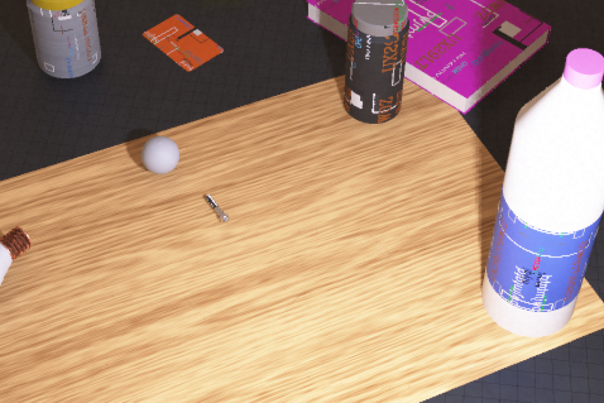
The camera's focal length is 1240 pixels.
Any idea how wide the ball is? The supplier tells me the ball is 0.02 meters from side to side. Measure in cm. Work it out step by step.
Actual size = 2.0 cm (from the question)
No estimate is needed, so the answer is 2.0 cm.
